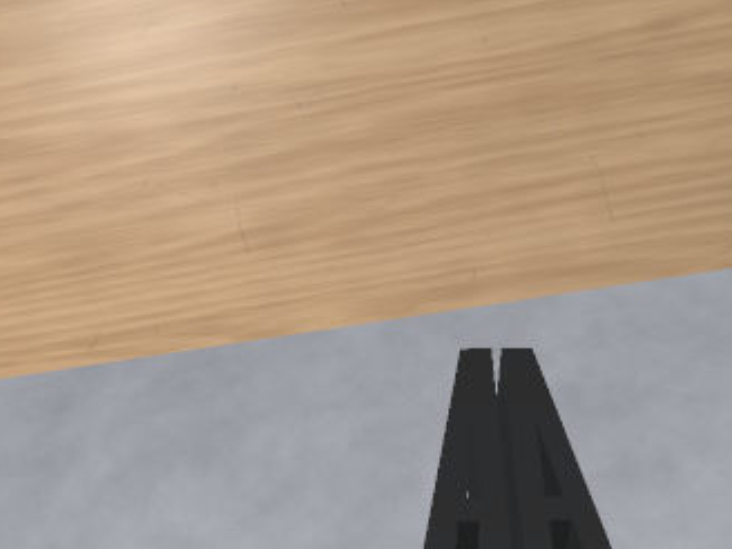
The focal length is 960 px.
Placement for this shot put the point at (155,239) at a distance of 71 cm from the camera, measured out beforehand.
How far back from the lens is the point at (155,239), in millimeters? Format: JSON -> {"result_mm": 710}
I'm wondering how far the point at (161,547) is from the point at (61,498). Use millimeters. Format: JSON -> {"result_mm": 154}
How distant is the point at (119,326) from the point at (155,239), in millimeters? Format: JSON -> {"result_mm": 98}
